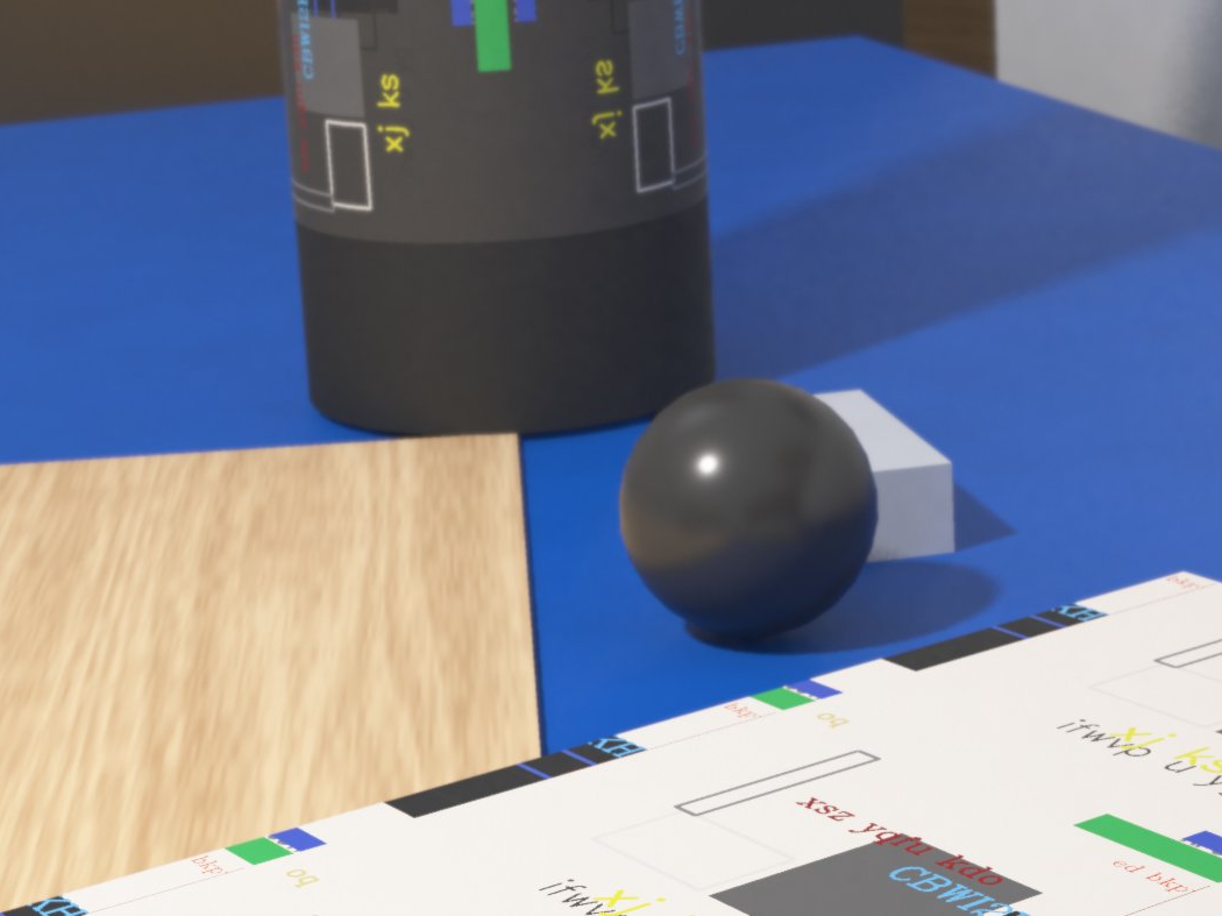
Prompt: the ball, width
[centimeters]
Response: ~4.2 centimeters

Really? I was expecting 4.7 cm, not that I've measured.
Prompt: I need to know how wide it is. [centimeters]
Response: ~4.2 centimeters

